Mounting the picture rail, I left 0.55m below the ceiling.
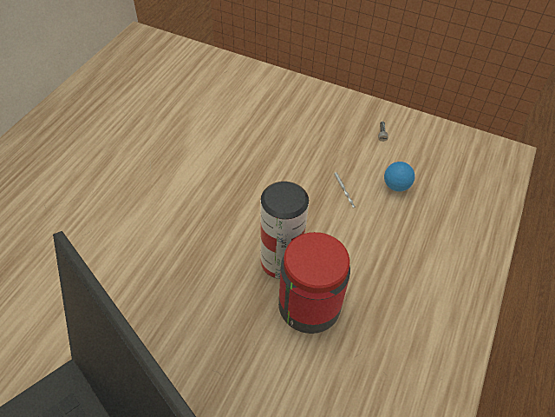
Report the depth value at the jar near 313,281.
About 0.534m.

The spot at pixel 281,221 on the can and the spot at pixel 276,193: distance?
About 0.034m.

